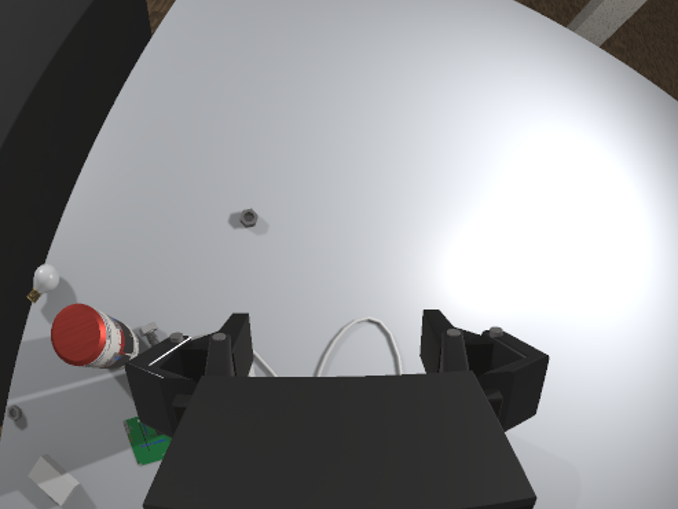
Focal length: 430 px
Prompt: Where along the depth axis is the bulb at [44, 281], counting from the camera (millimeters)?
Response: Around 406 mm.

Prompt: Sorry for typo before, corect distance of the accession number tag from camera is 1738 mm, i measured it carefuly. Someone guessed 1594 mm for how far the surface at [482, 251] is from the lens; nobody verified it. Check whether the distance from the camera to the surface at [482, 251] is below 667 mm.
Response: yes

